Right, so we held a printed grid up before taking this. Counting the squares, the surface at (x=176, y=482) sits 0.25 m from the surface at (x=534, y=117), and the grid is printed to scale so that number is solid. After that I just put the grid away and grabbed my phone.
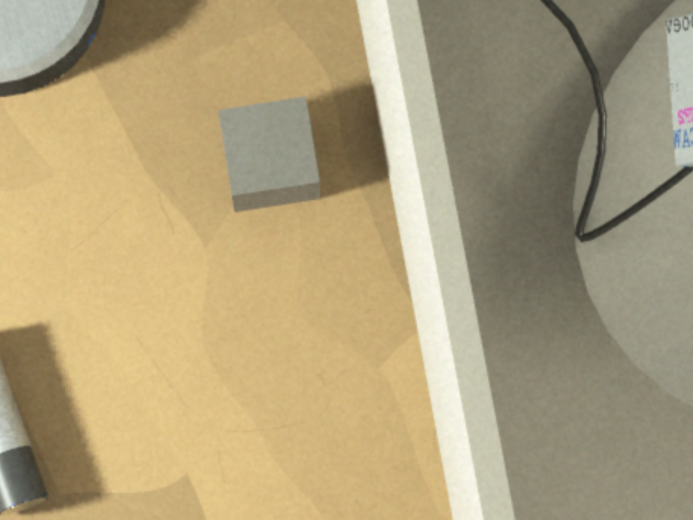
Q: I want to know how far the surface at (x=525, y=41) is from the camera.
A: Roughly 2.05 m
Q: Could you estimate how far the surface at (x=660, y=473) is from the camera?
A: Roughly 2.01 m
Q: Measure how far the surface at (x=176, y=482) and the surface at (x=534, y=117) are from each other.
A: 0.25 m
